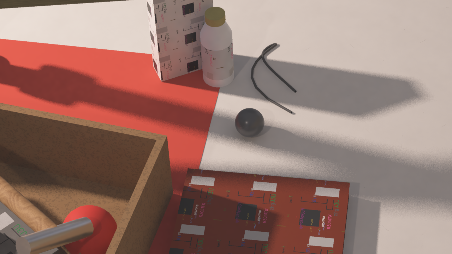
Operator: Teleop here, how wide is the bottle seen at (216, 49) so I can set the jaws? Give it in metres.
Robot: ~0.05 m
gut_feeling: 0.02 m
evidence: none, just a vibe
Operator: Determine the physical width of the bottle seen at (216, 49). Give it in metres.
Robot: ~0.05 m
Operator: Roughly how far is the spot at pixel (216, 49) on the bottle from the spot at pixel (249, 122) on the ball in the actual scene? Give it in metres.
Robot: ~0.13 m
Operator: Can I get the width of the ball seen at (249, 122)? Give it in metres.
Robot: ~0.04 m
